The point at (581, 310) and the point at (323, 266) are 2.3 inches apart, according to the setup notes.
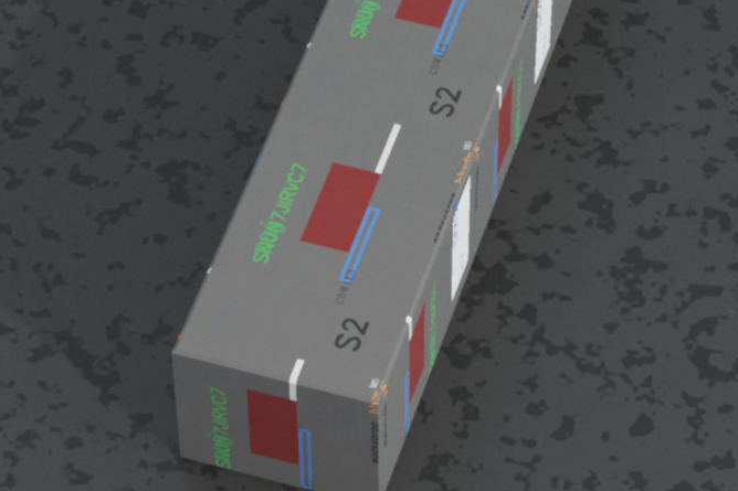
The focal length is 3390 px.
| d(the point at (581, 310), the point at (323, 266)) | 2.3 inches |
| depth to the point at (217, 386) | 22.8 inches |
